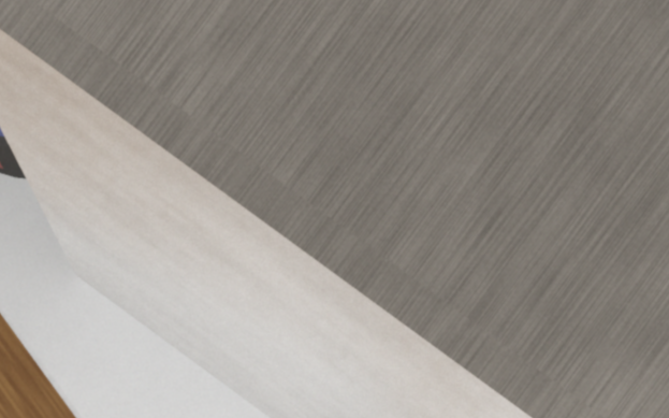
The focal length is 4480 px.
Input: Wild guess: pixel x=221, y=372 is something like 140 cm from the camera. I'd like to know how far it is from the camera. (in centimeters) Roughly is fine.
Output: 168 cm
